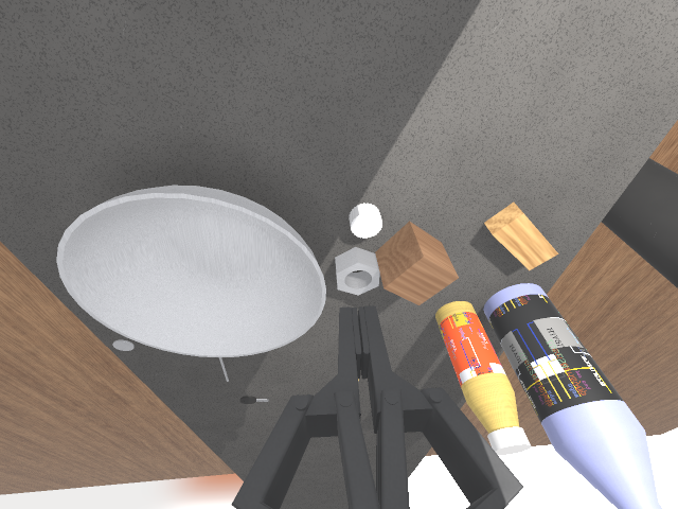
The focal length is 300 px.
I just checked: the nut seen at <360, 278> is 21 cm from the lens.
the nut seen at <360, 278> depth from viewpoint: 21 cm.
